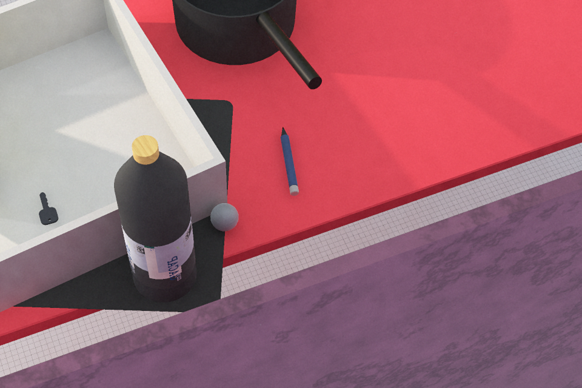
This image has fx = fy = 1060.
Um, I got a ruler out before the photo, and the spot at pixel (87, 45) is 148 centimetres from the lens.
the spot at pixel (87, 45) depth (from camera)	148 centimetres.
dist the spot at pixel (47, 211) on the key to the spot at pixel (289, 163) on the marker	31 centimetres.
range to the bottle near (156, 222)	112 centimetres.
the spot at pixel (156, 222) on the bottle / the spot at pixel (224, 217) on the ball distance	20 centimetres.
